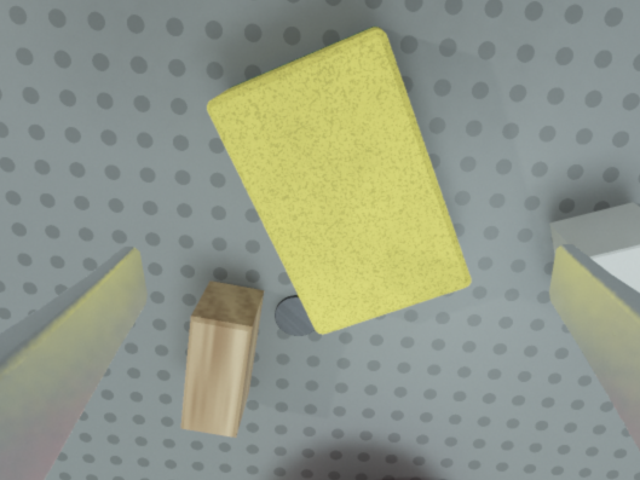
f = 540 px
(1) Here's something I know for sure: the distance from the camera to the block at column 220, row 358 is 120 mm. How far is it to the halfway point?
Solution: 60 mm
